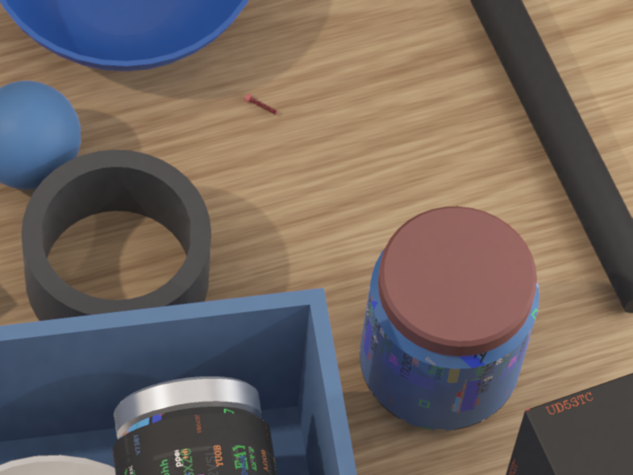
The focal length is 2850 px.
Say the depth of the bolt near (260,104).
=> 1.52 m
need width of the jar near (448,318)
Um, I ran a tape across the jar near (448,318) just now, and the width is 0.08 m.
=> 0.08 m
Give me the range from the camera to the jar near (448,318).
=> 1.37 m
